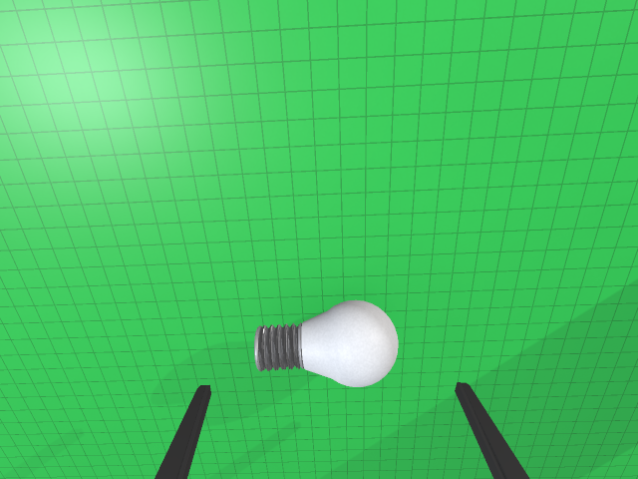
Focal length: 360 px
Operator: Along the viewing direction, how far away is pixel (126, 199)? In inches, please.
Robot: 5
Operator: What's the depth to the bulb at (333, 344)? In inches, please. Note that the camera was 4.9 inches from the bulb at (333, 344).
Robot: 4.9
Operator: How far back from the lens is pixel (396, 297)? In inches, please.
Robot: 5.8
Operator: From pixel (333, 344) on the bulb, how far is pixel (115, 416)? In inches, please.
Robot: 5.1
